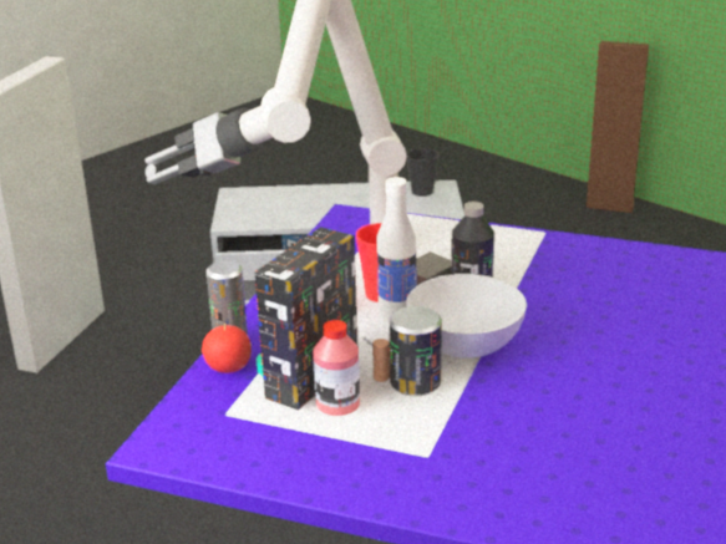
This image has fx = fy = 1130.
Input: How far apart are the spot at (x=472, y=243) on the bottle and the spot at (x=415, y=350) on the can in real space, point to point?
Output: ~0.29 m.
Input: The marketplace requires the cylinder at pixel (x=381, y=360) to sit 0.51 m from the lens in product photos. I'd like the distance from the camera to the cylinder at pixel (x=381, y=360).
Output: ~1.61 m.
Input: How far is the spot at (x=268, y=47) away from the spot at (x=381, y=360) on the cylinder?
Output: ~3.89 m.
